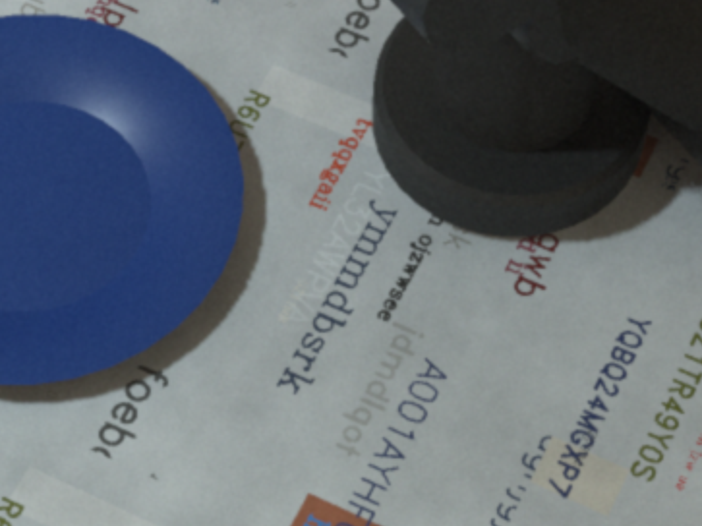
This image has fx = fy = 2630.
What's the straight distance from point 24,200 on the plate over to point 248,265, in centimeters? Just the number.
11.2
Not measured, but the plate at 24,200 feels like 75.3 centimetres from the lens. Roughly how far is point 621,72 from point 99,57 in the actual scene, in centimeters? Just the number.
27.6
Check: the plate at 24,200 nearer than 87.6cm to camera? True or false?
false
